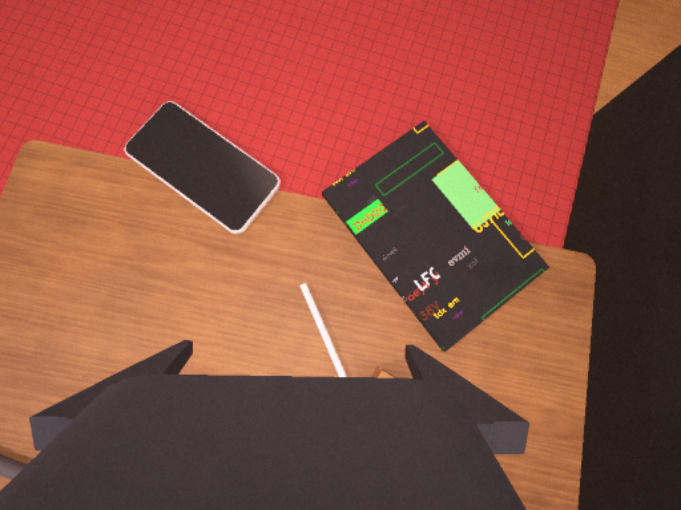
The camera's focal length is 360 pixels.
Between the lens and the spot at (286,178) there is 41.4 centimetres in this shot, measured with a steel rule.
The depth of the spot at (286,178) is 41.4 centimetres.
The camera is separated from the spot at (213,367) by 37.3 centimetres.
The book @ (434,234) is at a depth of 39.2 centimetres.
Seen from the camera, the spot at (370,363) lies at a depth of 37.7 centimetres.
